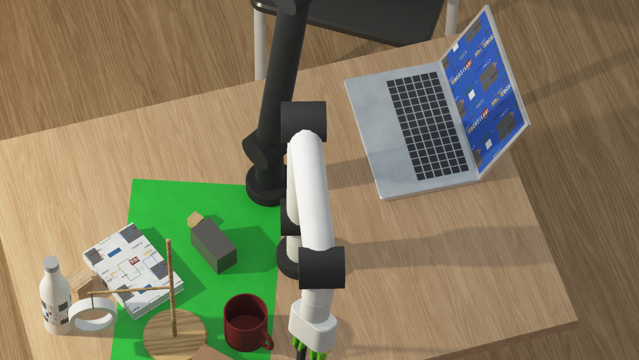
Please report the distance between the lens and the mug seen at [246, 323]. The distance from the camera to the mug seen at [246, 323] is 17.4 ft.
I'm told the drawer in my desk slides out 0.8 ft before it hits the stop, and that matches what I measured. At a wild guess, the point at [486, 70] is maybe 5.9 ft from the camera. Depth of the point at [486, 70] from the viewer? The distance between the lens and the point at [486, 70] is 18.1 ft.
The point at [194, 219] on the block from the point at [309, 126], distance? The vector from the point at [194, 219] on the block to the point at [309, 126] has a length of 2.3 ft.
